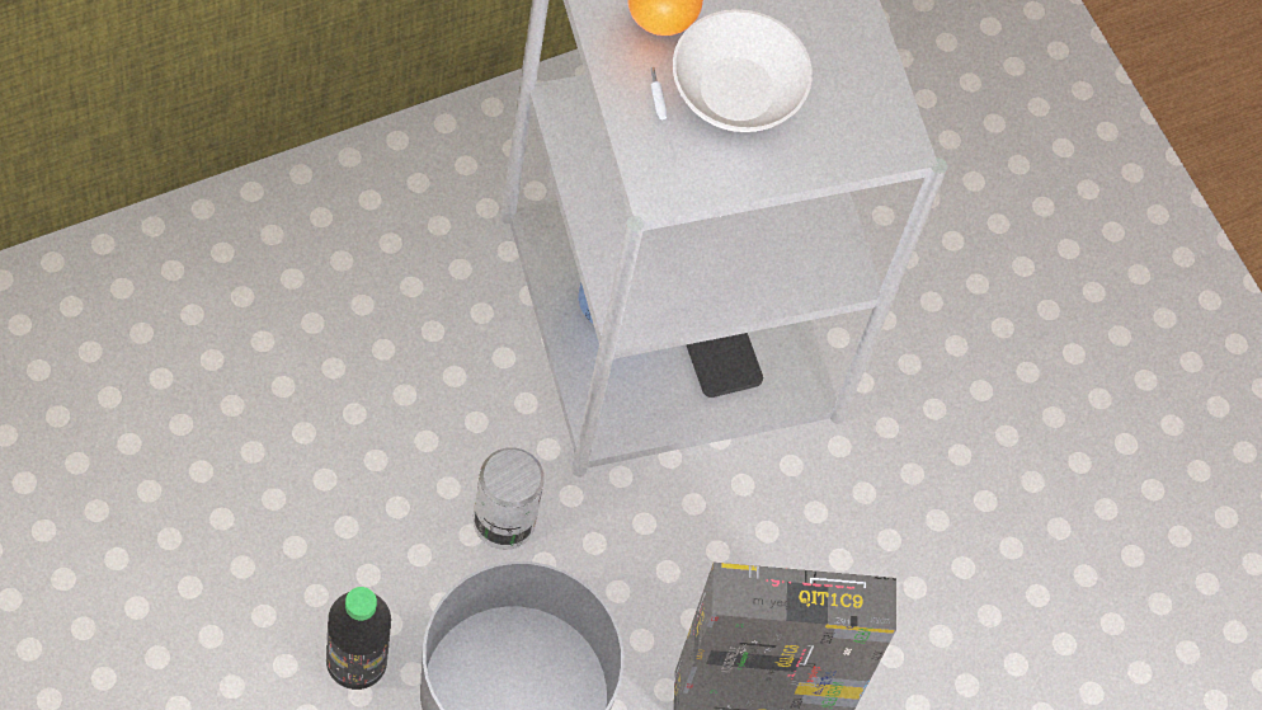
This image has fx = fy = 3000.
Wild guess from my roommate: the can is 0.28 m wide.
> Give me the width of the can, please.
Something like 0.06 m.
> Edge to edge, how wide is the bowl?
Just about 0.13 m.
